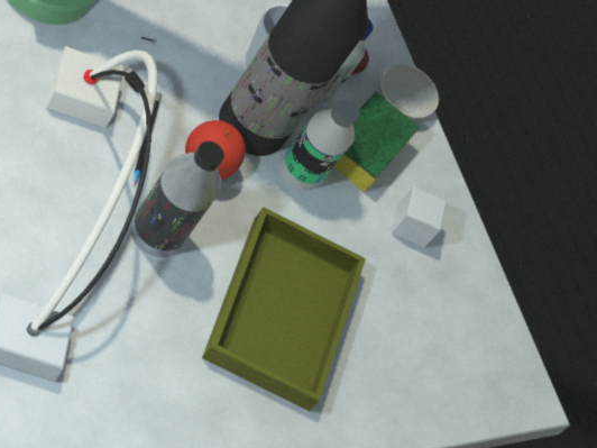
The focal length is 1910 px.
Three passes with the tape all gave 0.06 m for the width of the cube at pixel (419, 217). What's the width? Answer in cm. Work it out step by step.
Actual size ≈ 6.0 cm (as stated)
Answer: 6.0 cm
